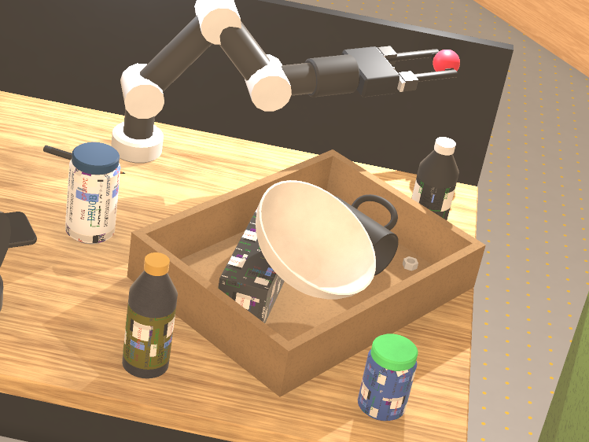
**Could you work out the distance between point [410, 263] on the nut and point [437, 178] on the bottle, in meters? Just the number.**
0.13

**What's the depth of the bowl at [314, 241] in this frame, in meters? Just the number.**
1.84

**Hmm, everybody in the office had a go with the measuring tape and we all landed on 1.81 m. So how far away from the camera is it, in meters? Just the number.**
1.81

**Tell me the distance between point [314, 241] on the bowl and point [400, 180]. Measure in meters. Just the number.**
0.35

